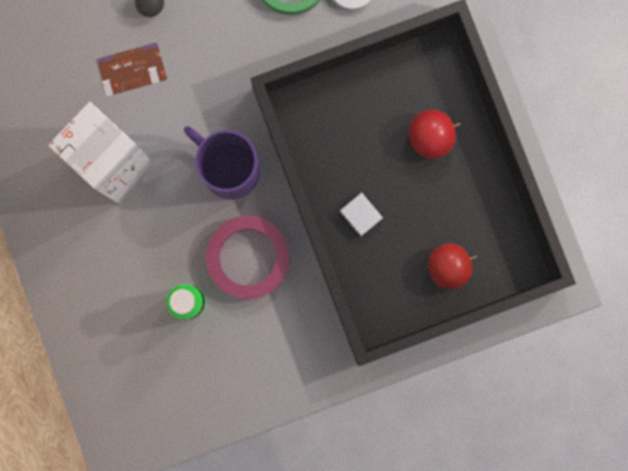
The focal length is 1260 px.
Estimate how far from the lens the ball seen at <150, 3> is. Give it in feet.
Around 5.5 feet.
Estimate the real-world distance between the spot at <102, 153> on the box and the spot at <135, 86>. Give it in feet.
Around 0.8 feet.
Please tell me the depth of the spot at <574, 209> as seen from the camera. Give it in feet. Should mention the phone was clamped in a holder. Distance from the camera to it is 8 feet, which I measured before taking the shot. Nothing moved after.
8 feet.
